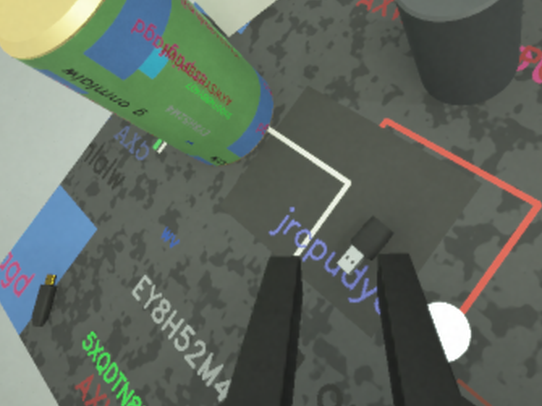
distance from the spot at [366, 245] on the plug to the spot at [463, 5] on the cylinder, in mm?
About 108mm.
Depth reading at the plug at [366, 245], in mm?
About 194mm.
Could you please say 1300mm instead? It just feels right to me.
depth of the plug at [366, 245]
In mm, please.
About 194mm.
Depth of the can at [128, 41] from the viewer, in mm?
About 172mm.
